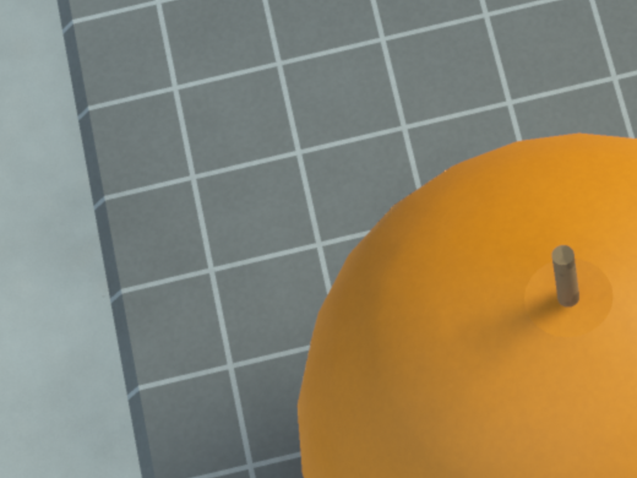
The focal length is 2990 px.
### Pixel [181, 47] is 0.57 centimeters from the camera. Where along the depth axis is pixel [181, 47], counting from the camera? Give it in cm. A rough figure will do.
I think there's been a mix-up: it looks like 44 centimeters, not 0.57 centimeters.

